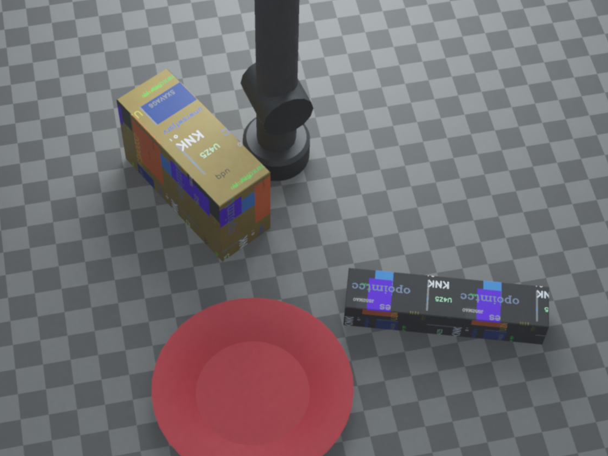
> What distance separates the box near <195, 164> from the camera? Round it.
1.3 m
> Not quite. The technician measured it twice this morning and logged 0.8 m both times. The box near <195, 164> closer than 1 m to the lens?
Yes
